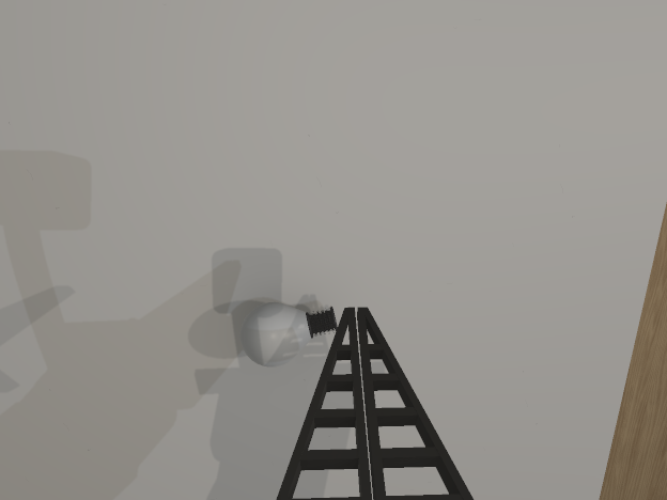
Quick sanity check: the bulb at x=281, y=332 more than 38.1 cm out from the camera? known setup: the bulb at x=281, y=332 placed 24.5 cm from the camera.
no
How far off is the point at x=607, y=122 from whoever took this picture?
around 28.2 cm
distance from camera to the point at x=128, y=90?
around 24 cm
